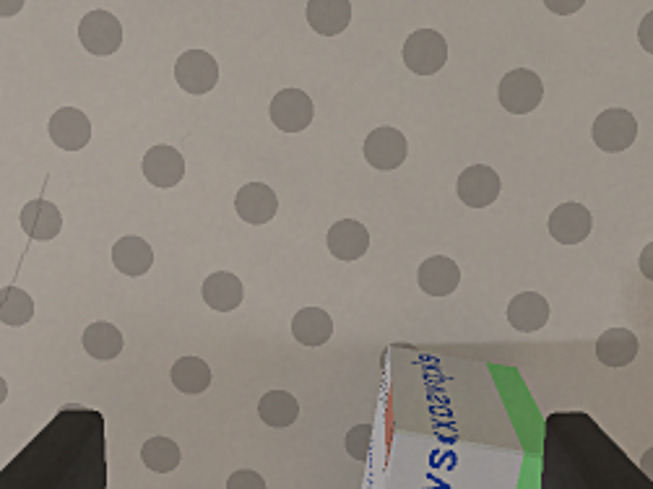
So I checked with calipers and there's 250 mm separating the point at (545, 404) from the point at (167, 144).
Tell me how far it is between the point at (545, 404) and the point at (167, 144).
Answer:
250 mm
